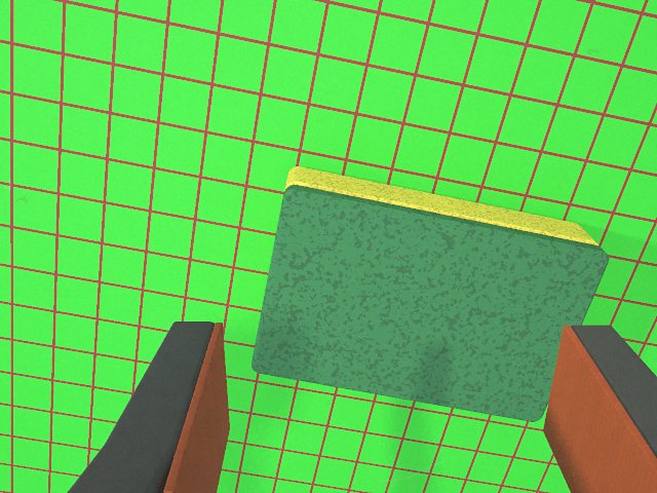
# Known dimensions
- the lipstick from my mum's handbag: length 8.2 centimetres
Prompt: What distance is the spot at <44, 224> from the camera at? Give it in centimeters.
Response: 19.5

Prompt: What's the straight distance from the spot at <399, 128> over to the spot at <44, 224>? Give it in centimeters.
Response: 11.3

